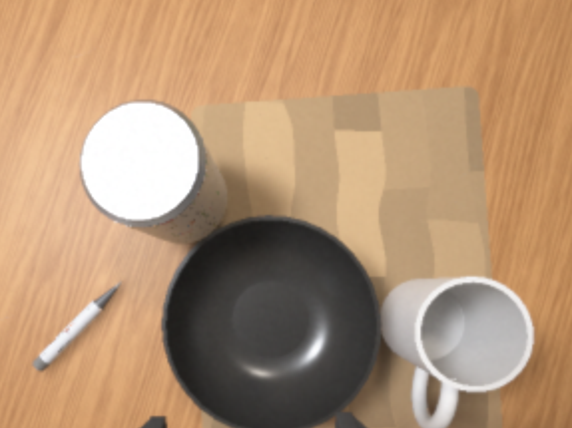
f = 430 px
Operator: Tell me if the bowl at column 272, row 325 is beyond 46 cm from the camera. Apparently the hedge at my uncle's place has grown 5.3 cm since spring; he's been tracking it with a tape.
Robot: Nope
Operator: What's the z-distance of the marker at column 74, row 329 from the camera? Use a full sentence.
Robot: The depth at the marker at column 74, row 329 is 31.8 cm.
